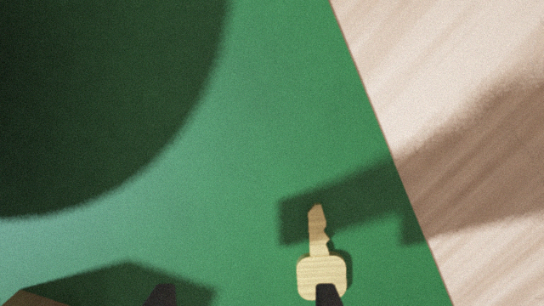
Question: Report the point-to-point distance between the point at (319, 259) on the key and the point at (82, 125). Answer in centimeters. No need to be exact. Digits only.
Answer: 10

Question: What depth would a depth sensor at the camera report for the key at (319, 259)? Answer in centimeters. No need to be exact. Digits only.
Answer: 15

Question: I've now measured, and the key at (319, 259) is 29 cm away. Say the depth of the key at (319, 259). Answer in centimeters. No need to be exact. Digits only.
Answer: 29

